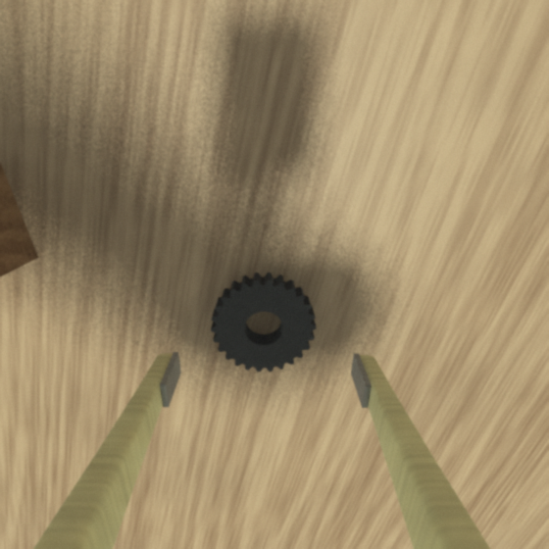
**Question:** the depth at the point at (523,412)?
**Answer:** ~0.165 m

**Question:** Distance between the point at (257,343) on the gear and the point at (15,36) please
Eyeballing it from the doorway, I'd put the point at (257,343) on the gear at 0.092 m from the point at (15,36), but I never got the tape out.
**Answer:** ~0.129 m

